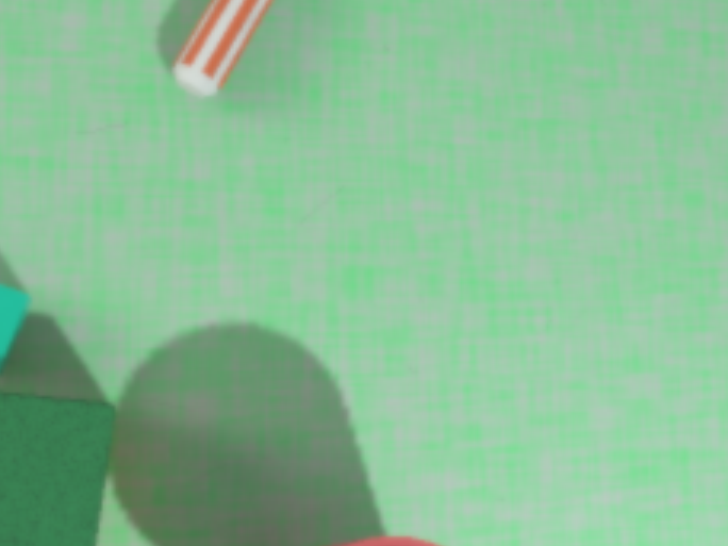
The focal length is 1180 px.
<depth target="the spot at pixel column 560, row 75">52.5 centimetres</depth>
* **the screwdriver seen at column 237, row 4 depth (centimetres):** 47.7
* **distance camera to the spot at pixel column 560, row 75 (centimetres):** 52.5
